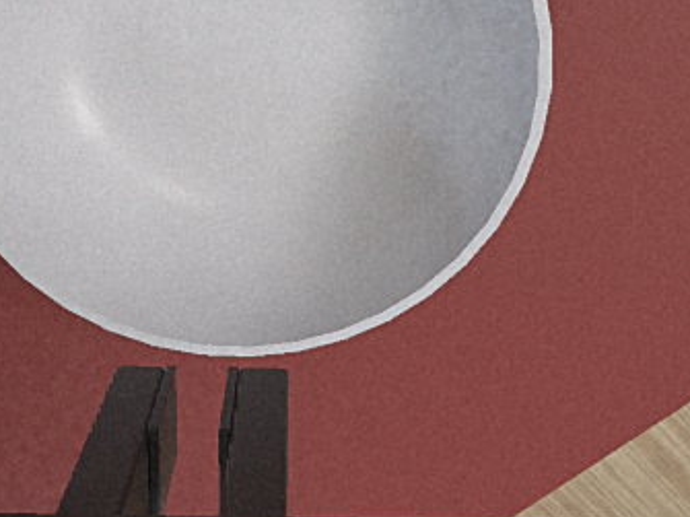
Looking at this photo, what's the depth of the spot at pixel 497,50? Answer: 22.5cm
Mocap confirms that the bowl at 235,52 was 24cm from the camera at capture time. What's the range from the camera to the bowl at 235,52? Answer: 24cm
